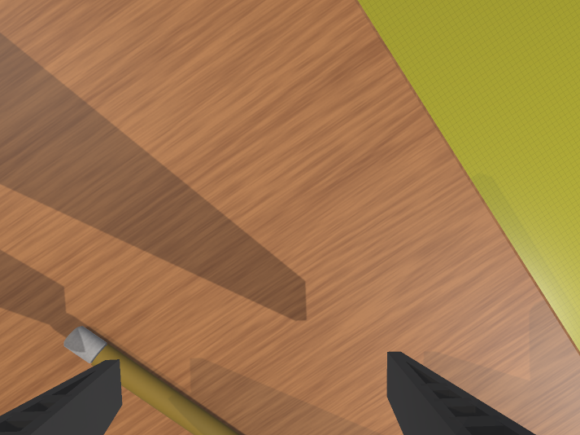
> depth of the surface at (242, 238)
about 0.144 metres
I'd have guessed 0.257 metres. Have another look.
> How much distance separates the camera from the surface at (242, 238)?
about 0.144 metres
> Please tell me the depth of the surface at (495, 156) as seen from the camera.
about 0.822 metres
